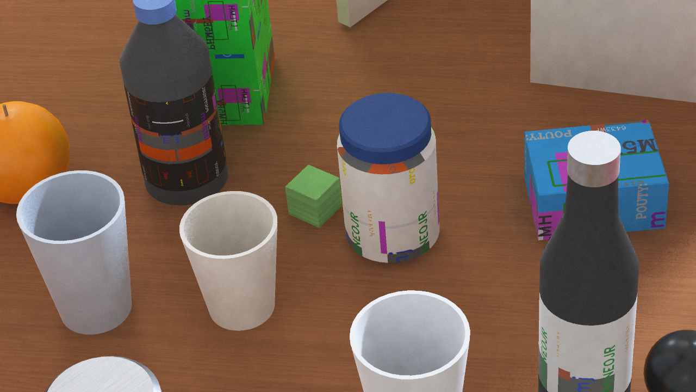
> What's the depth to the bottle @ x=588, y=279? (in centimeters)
95.2 centimetres.
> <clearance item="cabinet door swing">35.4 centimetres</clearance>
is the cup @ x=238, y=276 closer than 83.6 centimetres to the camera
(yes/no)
No.
